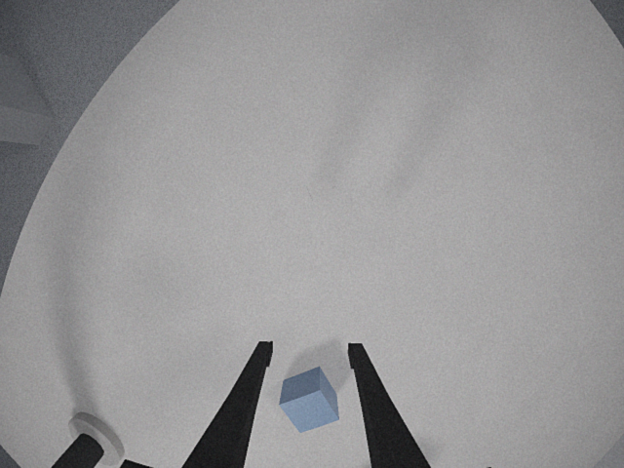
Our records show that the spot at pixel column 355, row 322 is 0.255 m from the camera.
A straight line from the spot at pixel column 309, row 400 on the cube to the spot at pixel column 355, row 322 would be 0.078 m long.
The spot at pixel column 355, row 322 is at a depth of 0.255 m.
